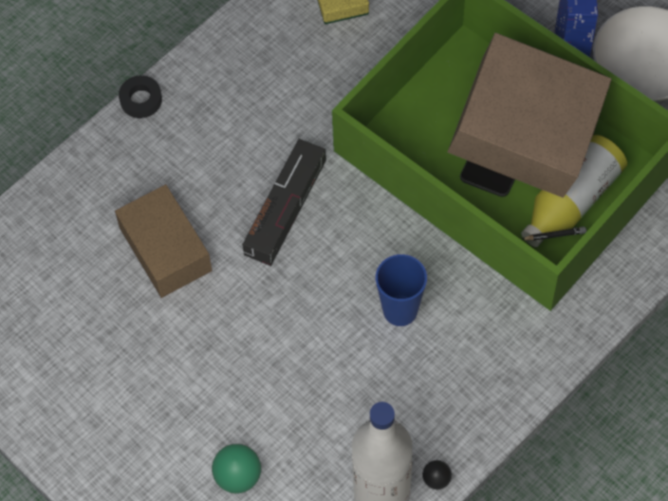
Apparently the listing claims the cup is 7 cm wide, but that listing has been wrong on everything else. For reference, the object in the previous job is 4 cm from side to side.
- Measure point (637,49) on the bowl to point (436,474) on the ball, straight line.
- Estimated: 75 cm.
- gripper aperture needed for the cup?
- I'd estimate 6 cm.
